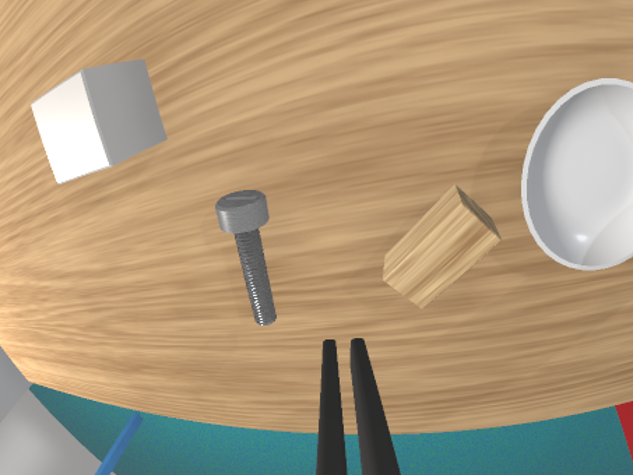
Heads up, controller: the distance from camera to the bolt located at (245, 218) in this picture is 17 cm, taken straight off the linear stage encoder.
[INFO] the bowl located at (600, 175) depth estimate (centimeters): 13.7
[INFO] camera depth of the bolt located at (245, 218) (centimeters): 17
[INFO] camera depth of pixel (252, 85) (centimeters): 16.2
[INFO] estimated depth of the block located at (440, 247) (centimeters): 15.5
